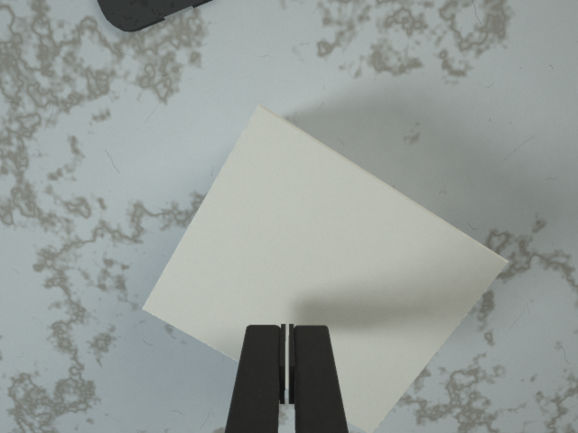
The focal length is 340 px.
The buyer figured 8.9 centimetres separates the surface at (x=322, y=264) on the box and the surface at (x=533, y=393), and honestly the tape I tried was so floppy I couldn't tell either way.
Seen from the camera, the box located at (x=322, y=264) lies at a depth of 11.7 centimetres.
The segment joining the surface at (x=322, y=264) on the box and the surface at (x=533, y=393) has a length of 17.7 centimetres.
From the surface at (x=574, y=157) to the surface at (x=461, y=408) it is 15.3 centimetres.
